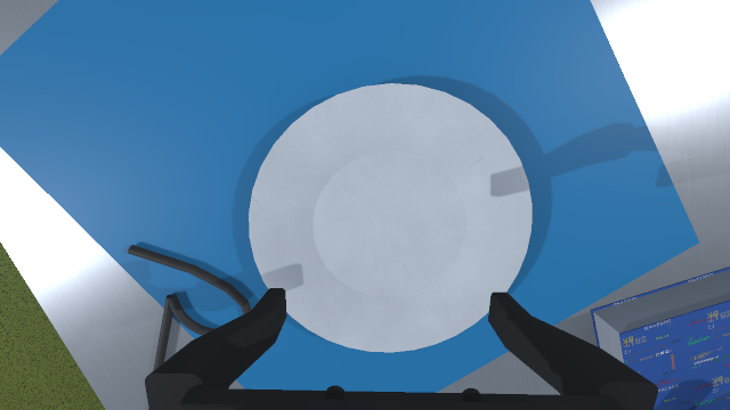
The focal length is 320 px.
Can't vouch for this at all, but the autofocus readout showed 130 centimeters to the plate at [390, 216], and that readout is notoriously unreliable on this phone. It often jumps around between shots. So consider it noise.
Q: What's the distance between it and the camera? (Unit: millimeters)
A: 231 mm
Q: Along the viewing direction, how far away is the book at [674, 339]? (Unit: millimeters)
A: 232 mm
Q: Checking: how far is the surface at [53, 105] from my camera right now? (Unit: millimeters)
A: 210 mm
